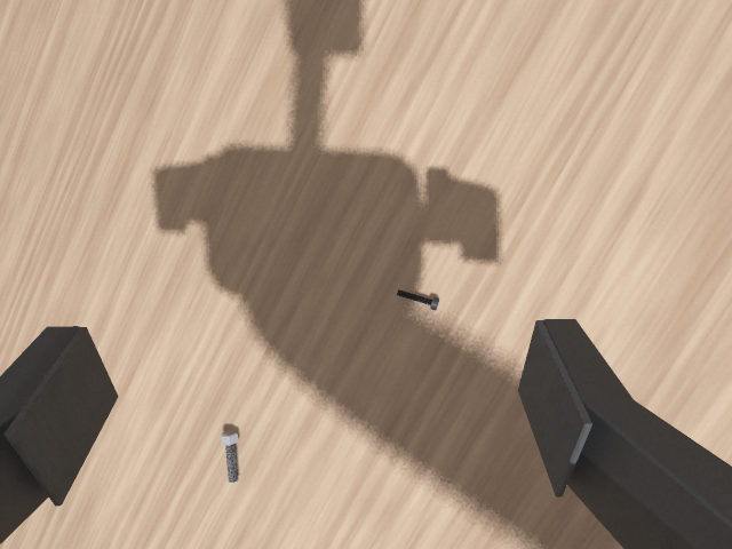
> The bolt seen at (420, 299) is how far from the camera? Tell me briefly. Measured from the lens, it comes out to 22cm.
That's 22cm.
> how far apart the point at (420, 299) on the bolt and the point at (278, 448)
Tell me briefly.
Straight line: 10.9cm.
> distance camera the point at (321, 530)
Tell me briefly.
The depth is 24.2cm.
